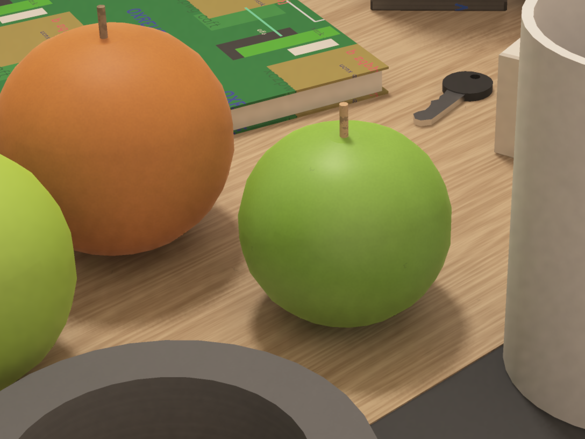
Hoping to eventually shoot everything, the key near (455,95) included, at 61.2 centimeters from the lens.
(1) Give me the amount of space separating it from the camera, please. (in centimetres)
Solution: It's about 58.1 centimeters away.
